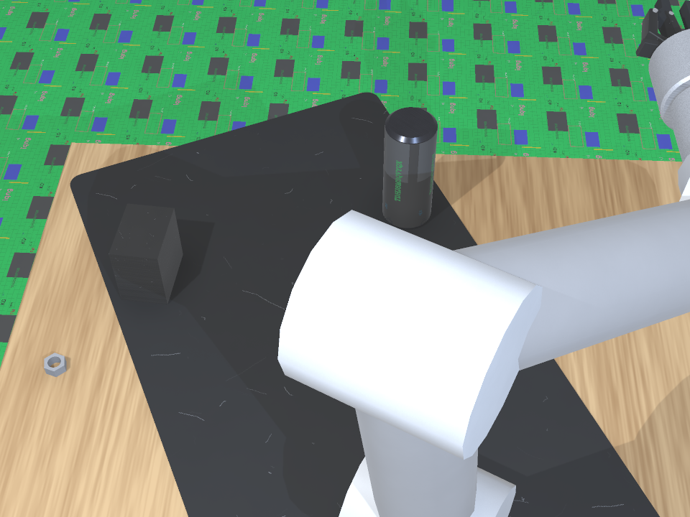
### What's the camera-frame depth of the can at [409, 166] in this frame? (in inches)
about 42.1 in

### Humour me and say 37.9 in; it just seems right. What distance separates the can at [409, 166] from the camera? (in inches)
about 42.1 in

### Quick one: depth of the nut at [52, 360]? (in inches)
about 40.8 in

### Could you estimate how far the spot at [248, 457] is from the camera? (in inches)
about 38.1 in

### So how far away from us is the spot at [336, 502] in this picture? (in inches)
about 36.9 in

